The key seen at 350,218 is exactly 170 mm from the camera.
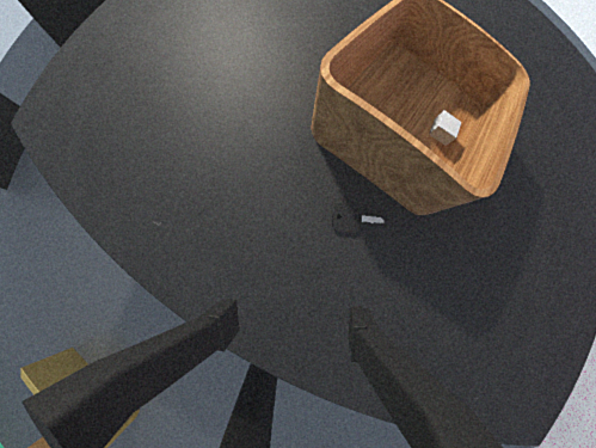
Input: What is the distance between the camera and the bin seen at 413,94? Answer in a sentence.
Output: It's 182 mm away.
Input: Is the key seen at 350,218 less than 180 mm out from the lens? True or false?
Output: True.
